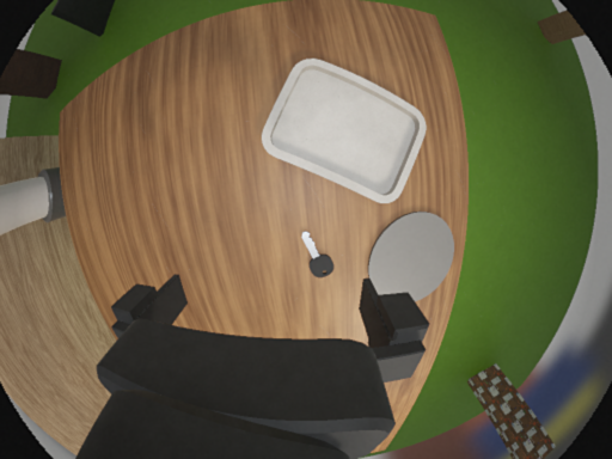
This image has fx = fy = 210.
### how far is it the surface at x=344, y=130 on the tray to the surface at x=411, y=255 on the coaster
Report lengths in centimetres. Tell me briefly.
Looks like 13.4 centimetres.

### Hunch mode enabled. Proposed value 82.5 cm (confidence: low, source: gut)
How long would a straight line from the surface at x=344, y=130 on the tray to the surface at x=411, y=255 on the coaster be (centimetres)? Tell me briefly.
~13.4 centimetres

